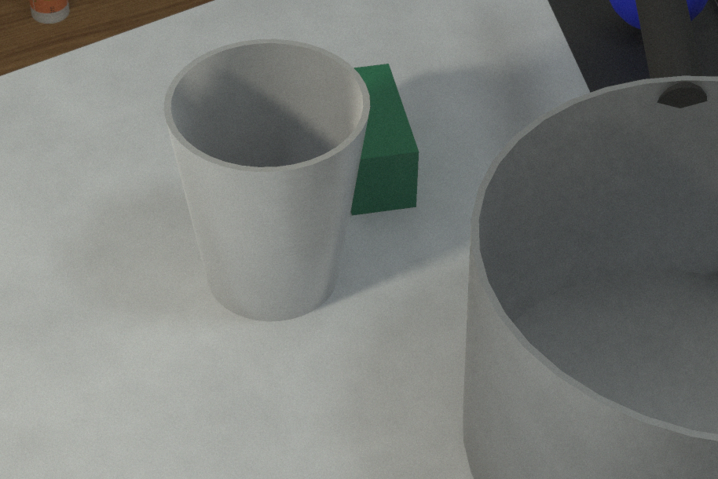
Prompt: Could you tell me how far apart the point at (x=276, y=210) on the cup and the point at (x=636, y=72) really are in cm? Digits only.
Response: 27.4

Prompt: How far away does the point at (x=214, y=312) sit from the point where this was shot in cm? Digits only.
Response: 80.4

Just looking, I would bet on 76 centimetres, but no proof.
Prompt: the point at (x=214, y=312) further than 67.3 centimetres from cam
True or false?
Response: True

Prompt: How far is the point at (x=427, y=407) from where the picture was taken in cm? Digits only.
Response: 76.5

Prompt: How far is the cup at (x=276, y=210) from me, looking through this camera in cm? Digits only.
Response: 73.8

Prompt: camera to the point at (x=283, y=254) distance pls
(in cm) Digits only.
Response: 76.2

